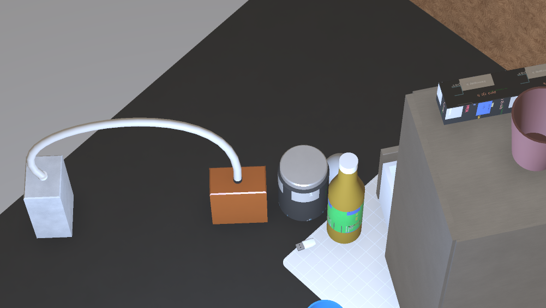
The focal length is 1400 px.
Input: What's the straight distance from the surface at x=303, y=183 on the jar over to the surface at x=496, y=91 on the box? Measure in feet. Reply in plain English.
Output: It's about 1.7 feet.
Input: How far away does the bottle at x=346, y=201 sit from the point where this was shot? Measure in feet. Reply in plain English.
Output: Its depth is about 7.5 feet.
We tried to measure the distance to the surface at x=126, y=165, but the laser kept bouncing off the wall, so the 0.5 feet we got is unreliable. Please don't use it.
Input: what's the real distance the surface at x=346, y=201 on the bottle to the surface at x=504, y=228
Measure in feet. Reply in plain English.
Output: Around 1.5 feet.
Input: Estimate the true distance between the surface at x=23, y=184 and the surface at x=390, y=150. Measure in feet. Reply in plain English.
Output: Around 4.6 feet.
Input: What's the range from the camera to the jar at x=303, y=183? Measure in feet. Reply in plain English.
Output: Depth: 7.6 feet.
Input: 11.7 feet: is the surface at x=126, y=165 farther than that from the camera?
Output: no
